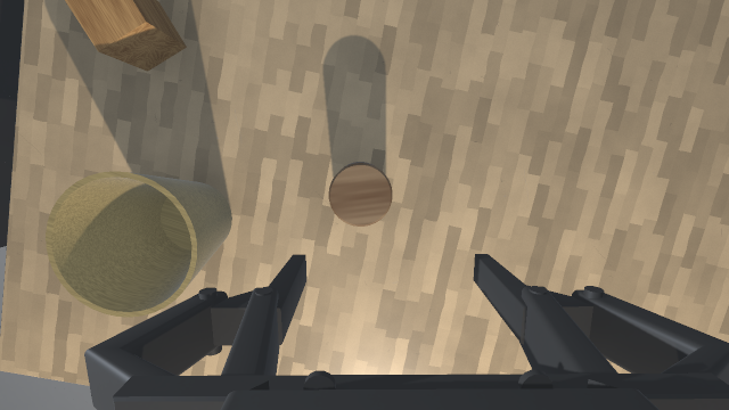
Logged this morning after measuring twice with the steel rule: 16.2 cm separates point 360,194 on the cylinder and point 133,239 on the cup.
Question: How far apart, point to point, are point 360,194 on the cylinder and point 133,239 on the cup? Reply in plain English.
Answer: That's given as 16.2 cm.

